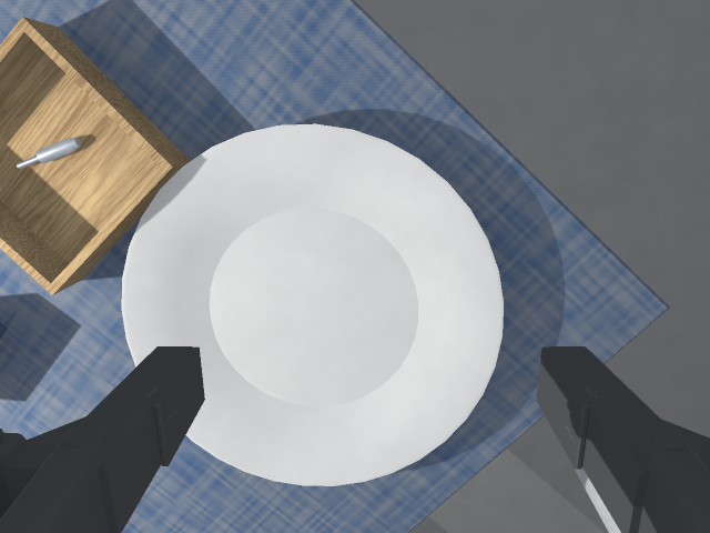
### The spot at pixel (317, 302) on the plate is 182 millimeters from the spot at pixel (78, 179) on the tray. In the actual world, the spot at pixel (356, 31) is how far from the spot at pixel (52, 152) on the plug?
roughly 211 millimeters

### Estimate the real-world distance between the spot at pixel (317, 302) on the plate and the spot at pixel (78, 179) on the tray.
182 millimeters

